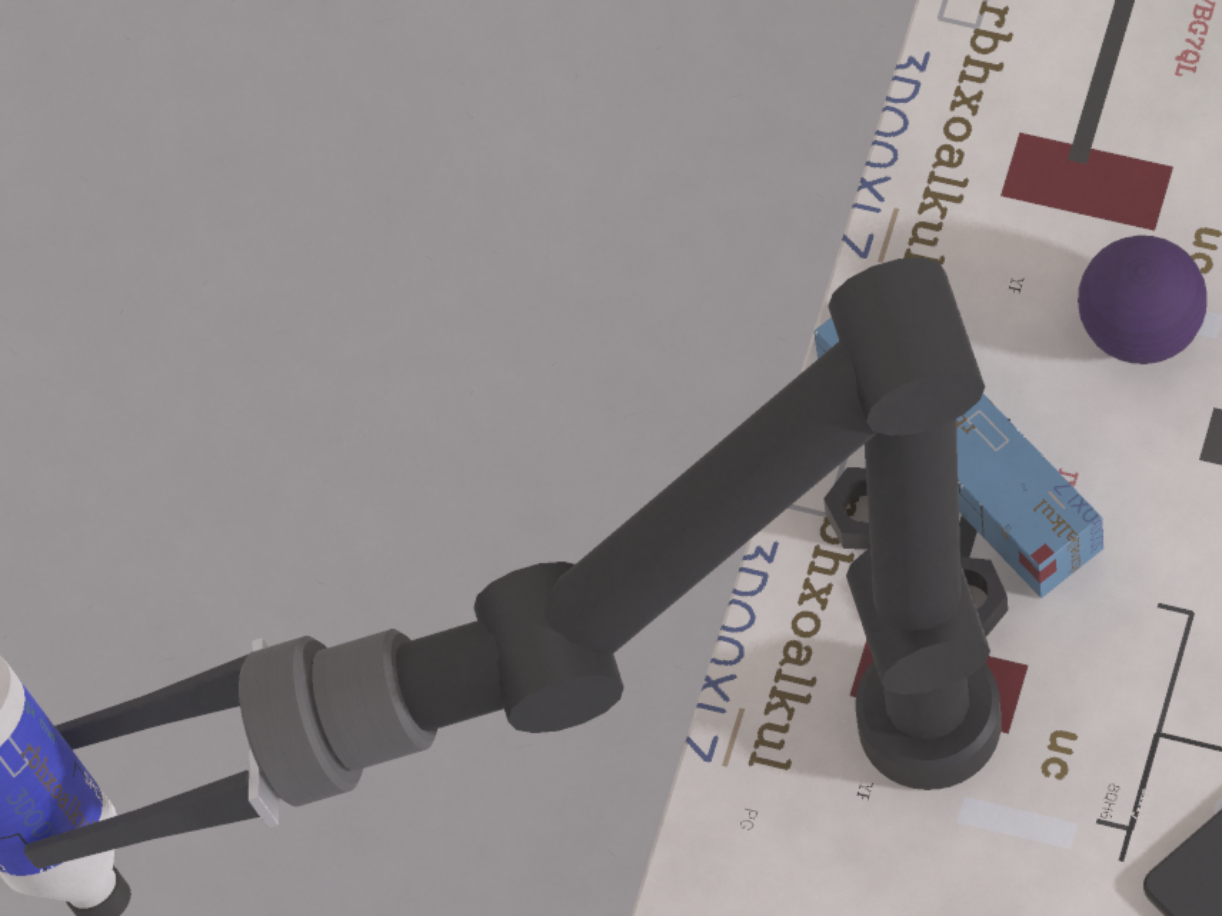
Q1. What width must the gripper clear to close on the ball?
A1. 0.07 m

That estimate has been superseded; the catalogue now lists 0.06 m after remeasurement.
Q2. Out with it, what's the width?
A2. 0.06 m

